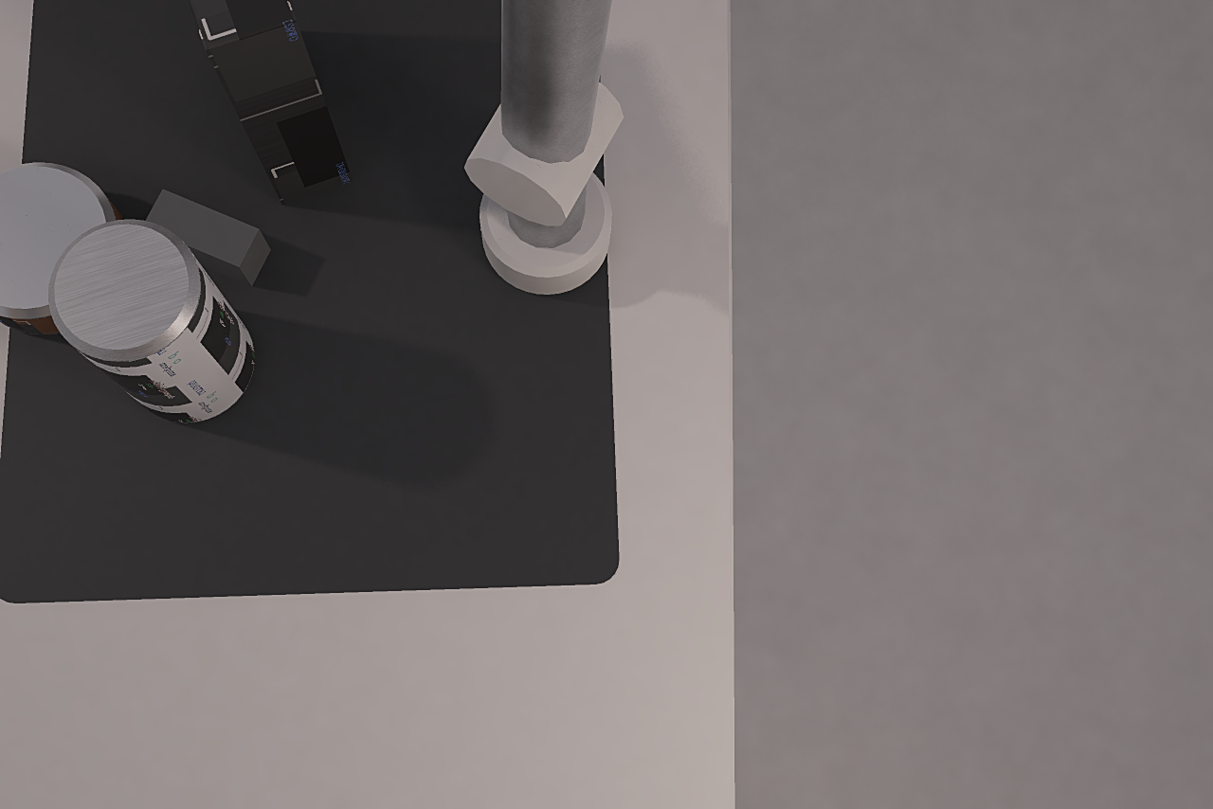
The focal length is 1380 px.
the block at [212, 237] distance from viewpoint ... 70.9 cm
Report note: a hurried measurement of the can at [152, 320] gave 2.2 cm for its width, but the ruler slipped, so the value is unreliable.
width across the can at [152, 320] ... 6.5 cm
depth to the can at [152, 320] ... 60.2 cm
